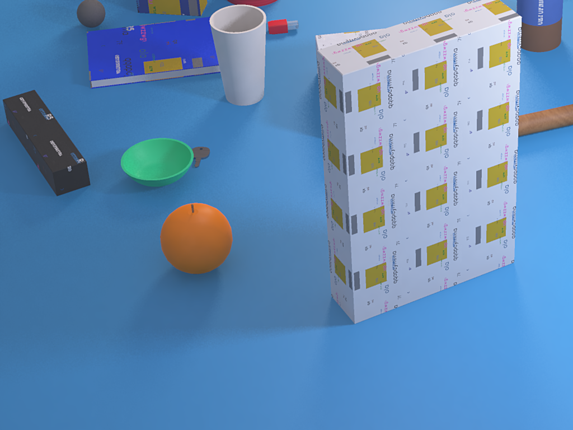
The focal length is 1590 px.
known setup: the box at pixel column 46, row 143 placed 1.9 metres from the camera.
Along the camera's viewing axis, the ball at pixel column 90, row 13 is 2.16 metres out.
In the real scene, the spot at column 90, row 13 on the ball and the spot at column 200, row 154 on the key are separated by 0.35 metres, point to point.
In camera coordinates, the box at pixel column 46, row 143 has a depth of 1.9 metres.
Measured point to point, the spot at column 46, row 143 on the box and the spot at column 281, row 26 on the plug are 0.4 metres apart.
